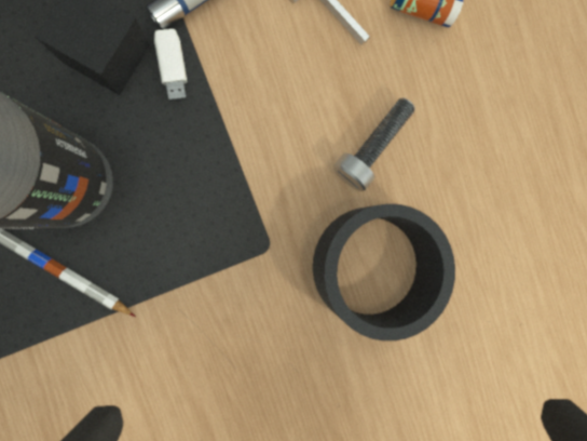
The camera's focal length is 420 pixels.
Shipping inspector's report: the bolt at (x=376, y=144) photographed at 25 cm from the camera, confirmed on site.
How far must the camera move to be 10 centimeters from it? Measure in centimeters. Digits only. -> 15
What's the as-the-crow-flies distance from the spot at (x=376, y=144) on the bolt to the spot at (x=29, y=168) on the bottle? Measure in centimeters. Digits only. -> 17.4
